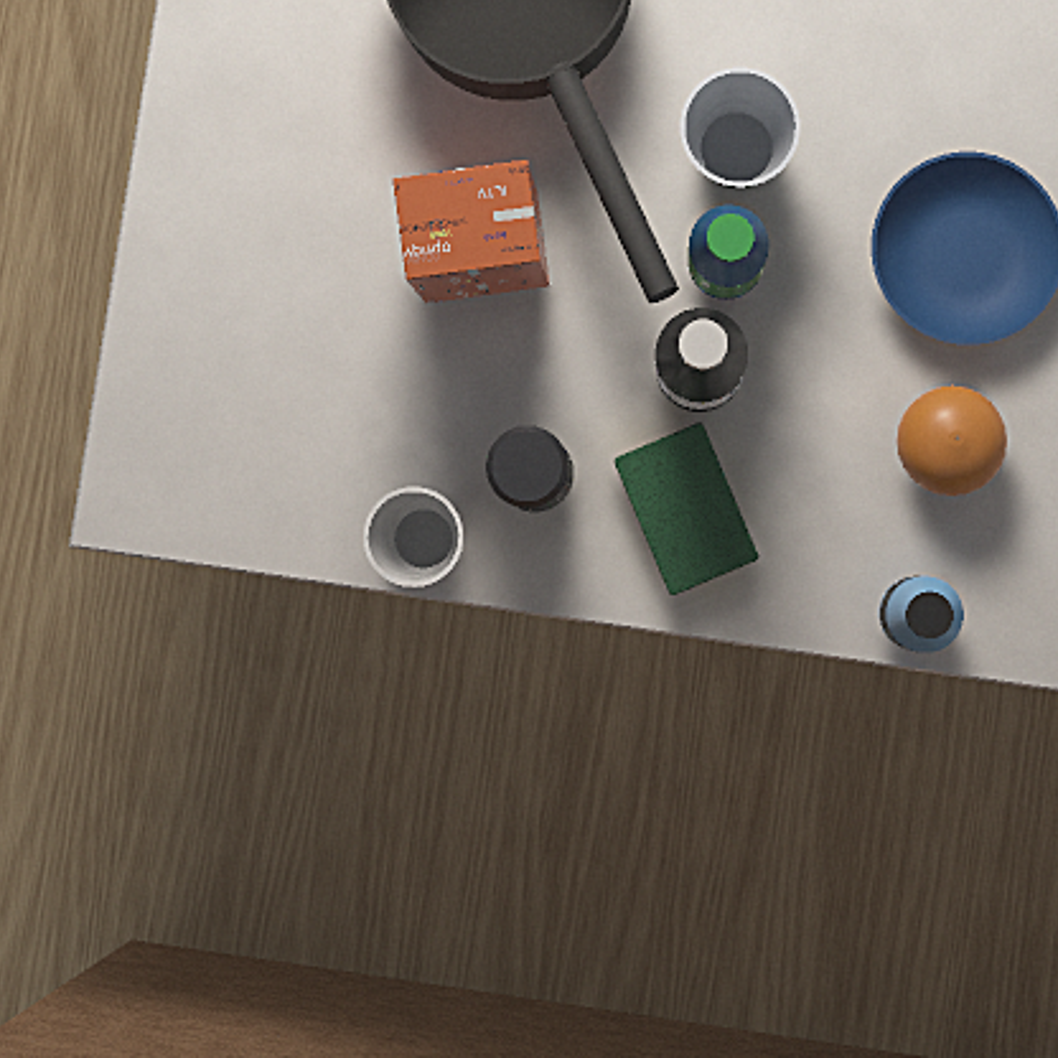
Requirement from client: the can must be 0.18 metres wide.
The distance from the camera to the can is 2.09 metres.
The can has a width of 0.06 metres.
